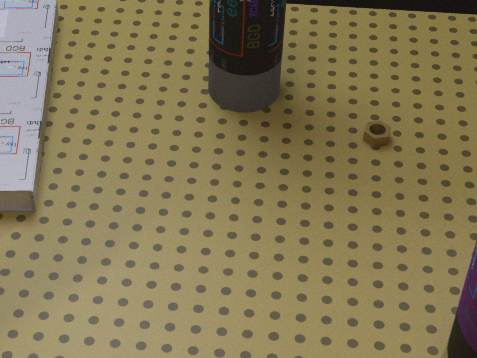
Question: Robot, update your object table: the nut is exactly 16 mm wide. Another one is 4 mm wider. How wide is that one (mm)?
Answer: 20 mm.

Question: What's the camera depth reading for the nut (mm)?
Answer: 705 mm.

